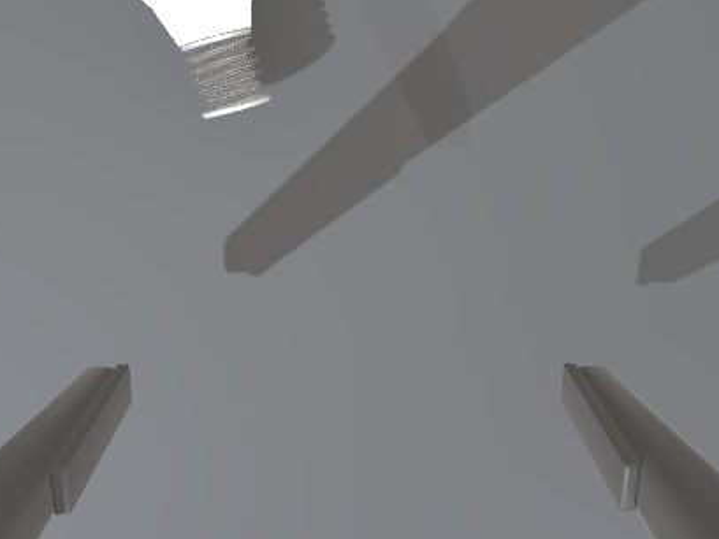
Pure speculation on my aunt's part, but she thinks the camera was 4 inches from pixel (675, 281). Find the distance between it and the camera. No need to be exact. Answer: About 7 inches from the camera.
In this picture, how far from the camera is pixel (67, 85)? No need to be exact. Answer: Somewhere near 6 inches.
